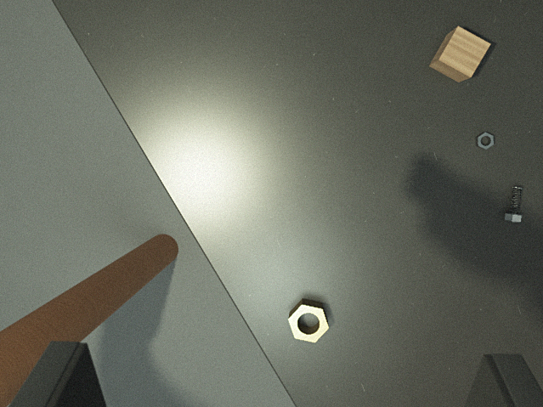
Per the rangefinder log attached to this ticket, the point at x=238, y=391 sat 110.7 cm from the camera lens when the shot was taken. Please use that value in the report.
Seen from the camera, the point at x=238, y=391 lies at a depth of 110.7 cm.
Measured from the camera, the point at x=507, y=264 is 32.3 cm away.
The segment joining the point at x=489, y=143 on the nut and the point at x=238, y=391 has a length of 97.5 cm.
